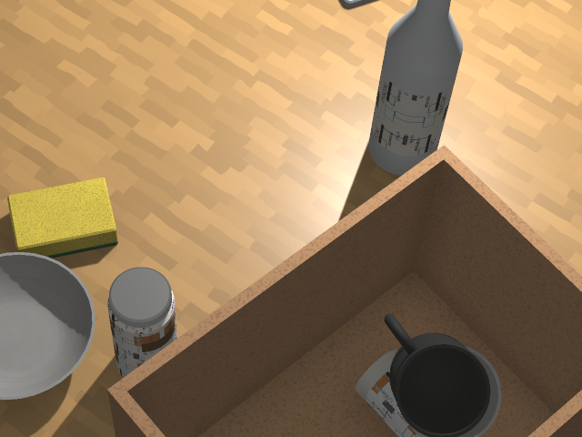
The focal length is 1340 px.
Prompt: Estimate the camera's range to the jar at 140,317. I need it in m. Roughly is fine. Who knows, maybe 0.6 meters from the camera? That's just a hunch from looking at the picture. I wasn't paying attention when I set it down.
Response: 1.2 meters.

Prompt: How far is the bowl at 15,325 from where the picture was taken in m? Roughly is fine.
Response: 1.4 meters.

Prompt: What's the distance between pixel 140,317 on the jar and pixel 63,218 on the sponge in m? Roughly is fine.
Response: 0.2 meters.

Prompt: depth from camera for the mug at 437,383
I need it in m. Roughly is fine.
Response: 1.2 meters.

